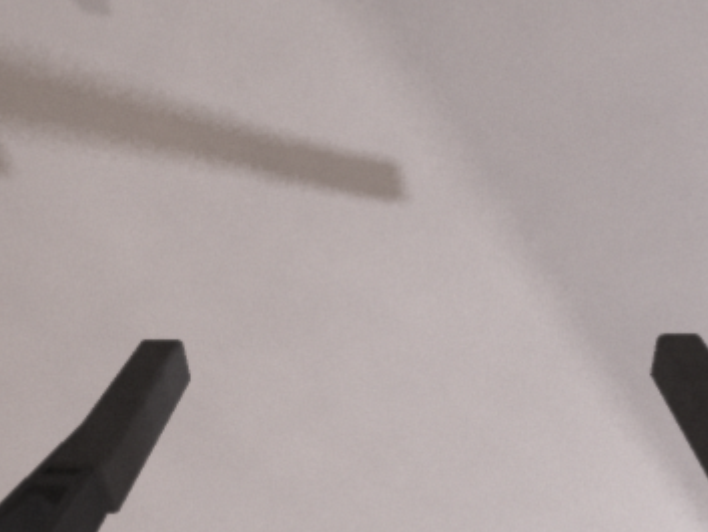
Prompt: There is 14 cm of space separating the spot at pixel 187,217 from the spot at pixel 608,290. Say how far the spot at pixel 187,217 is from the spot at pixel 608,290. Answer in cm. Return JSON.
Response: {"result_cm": 14}

